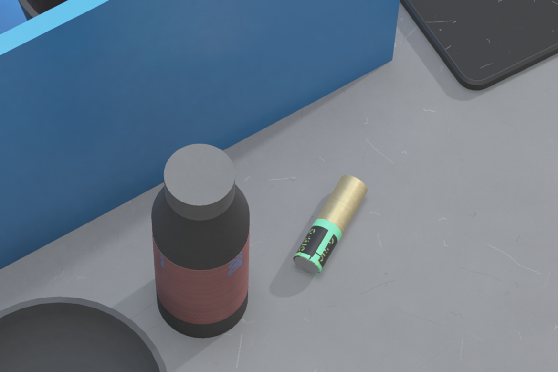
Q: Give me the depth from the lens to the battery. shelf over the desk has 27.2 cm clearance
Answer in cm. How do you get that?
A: True size ≈ 1.4 cm
Opposite edges: (317, 216), (343, 232)
Size in pixels = sqrt((343 - 317)^2 + (232 - 216)^2) = 31 px
Focal length ≈ 2110 px
Depth = focal length * true size / size in pixels = 2110 * 1.4 / 31 = 95.3 cm
